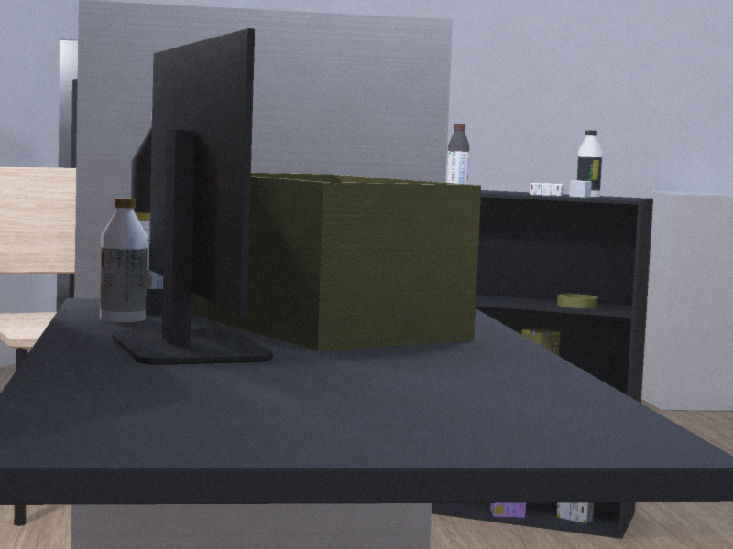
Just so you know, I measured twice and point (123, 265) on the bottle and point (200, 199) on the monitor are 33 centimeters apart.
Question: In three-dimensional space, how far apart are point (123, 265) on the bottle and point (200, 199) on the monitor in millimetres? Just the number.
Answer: 330

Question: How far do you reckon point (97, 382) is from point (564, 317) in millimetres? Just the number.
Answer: 2183

